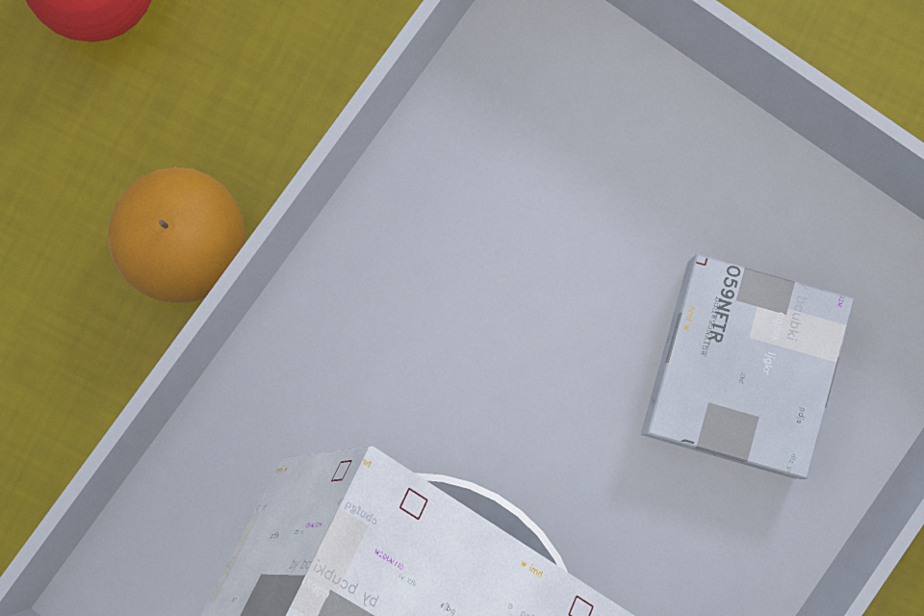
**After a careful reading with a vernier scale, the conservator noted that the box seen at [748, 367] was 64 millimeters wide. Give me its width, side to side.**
64 millimeters

